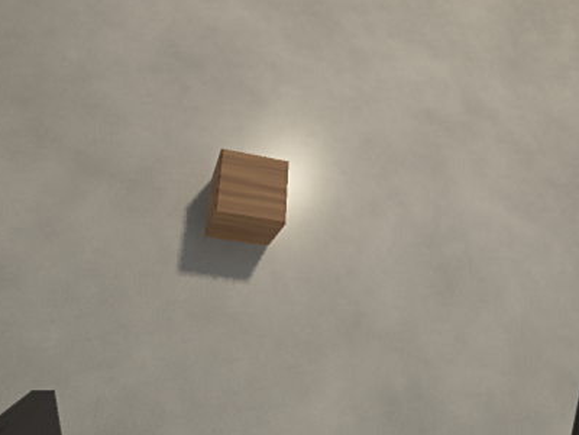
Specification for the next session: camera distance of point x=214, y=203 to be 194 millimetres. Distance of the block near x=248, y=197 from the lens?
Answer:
232 millimetres
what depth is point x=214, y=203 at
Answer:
227 millimetres
